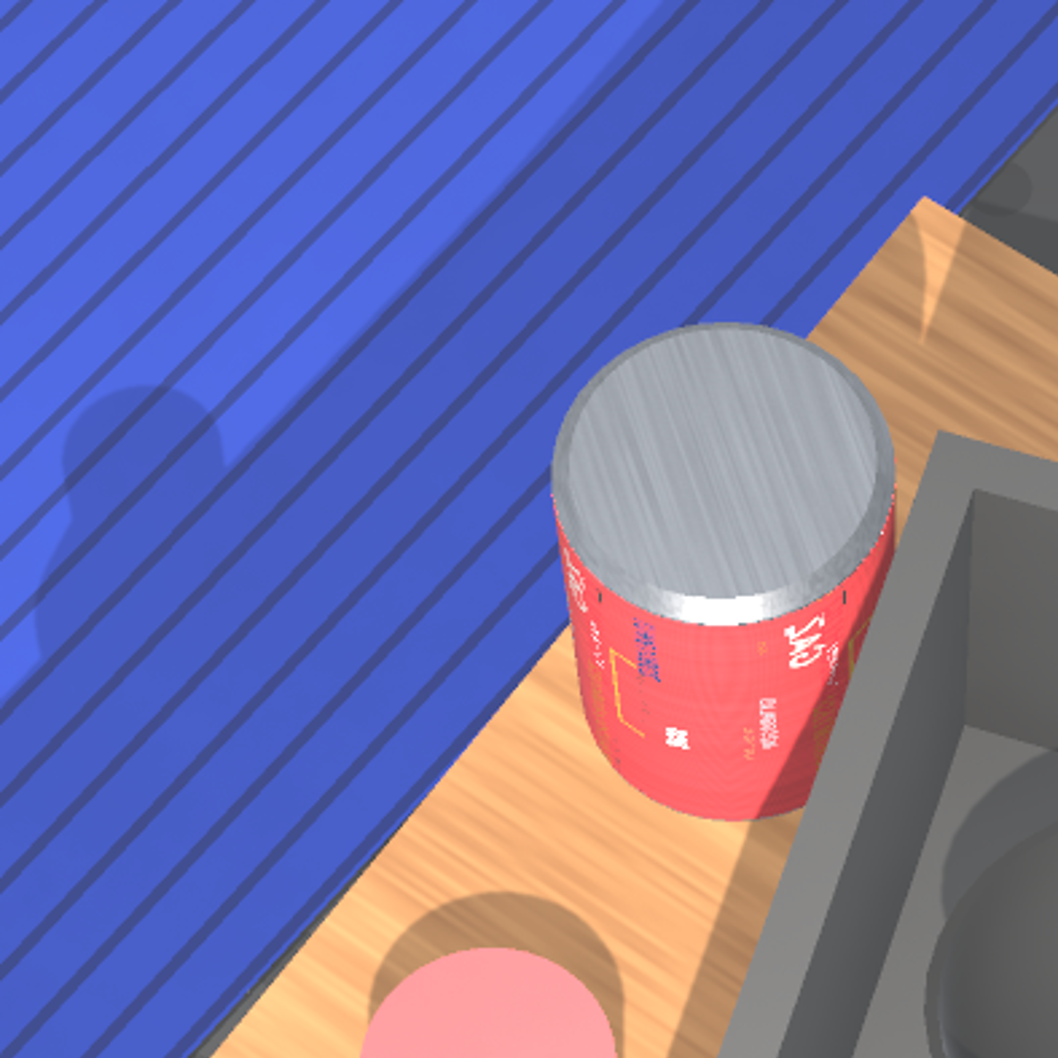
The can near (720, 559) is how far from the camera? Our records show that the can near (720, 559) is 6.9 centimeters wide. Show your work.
Physical span ~ 6.9 cm (from the question)
Endpoints: (565, 571), (887, 571)
Span in pixels = 887 - 565 = 322 px
Focal length ~ 4400 px
Distance = focal length * physical span / span in pixels = 4400 * 6.9 / 322 = 94.3 cm
